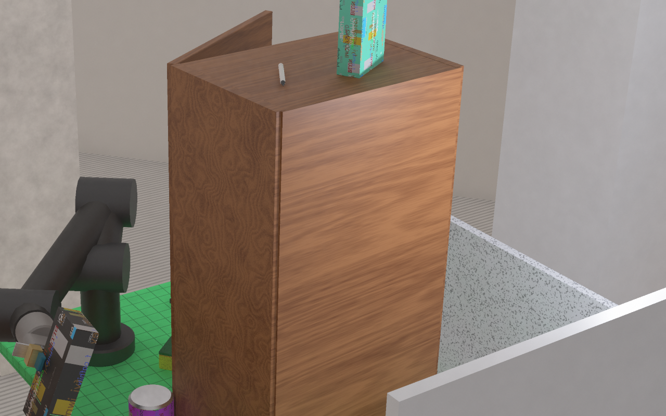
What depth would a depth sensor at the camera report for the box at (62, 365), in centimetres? 184 cm
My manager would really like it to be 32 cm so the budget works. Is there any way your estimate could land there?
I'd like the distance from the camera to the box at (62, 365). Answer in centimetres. 184 cm
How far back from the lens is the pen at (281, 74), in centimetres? 173 cm
